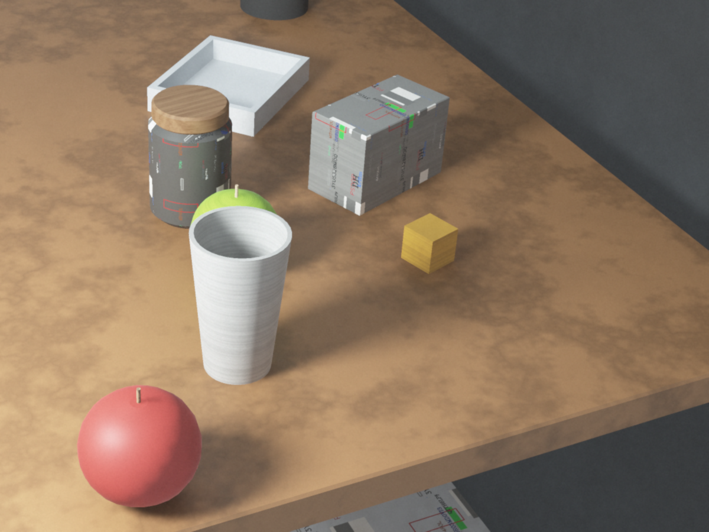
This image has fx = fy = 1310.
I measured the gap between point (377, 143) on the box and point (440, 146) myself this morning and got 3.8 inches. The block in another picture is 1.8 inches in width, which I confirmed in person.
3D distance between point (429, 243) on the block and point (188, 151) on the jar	7.9 inches
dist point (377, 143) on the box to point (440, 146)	3.8 inches
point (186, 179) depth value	40.6 inches
